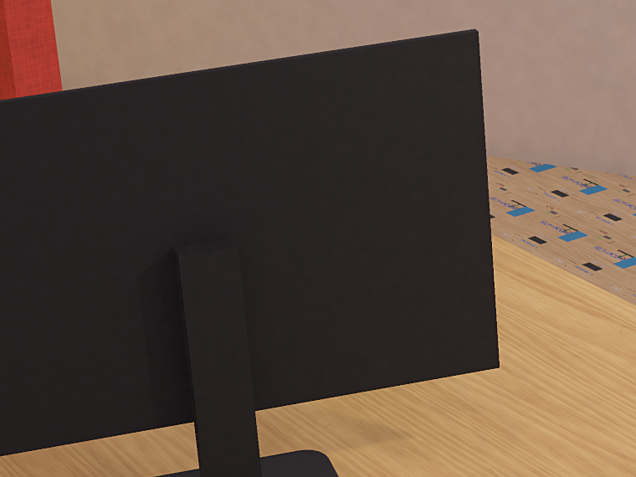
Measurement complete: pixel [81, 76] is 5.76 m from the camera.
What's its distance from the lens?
5.76 m.
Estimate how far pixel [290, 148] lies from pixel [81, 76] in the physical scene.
3.89 m.
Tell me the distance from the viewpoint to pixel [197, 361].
1.94 m.
